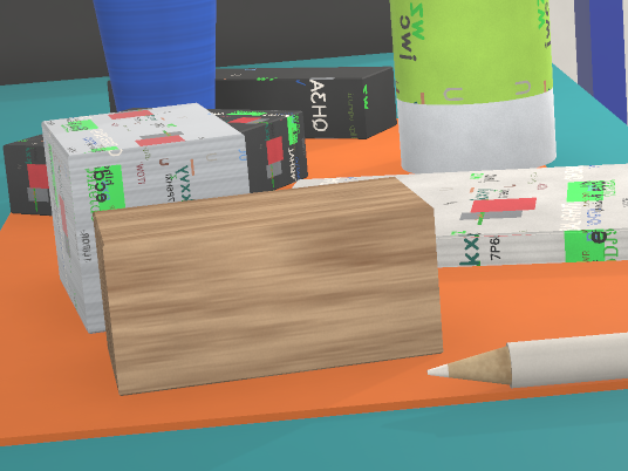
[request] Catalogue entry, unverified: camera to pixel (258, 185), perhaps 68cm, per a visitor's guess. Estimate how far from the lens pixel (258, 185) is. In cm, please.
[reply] 95.6
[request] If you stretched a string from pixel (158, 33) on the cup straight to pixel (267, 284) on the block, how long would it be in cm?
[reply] 45.6
